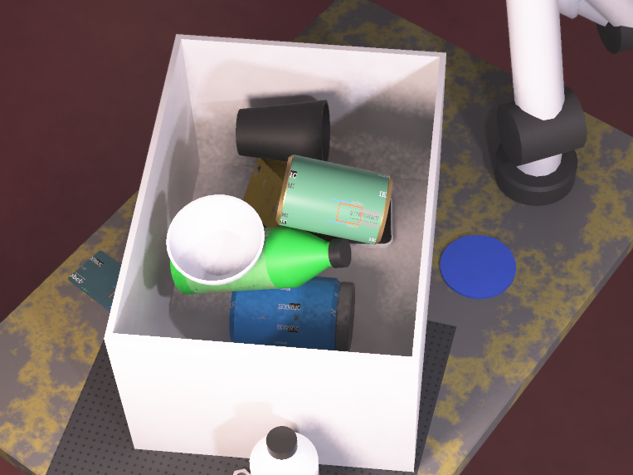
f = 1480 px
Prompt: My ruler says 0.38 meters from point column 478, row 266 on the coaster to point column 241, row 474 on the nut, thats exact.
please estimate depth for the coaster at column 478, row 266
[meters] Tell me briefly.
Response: Depth: 1.73 meters.

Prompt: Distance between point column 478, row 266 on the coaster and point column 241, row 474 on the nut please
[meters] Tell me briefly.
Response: The answer is 0.38 meters.

